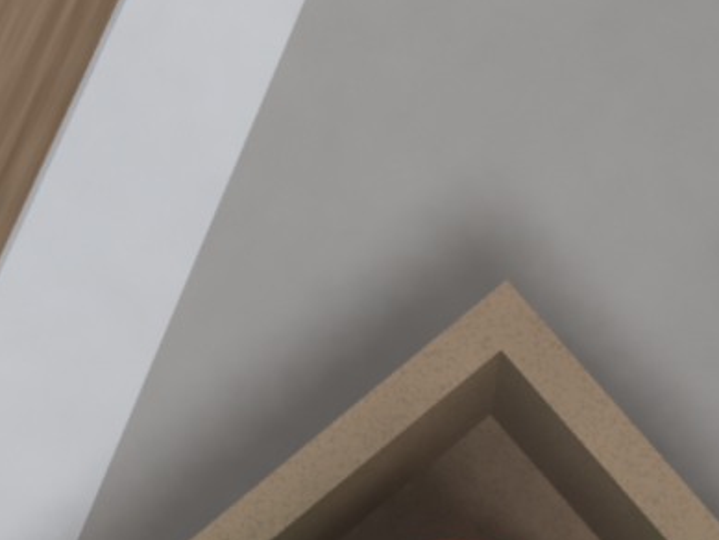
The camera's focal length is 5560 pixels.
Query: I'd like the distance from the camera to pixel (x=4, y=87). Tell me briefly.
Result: The camera sees pixel (x=4, y=87) at a depth of 220 centimeters.
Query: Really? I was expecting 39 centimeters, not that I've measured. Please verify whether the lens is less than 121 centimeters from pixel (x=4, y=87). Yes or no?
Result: no
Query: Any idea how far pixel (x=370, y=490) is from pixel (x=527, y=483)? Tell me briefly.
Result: The direct distance between pixel (x=370, y=490) and pixel (x=527, y=483) works out to 5 centimeters.
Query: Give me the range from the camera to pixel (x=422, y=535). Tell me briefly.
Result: Pixel (x=422, y=535) is at a depth of 139 centimeters.
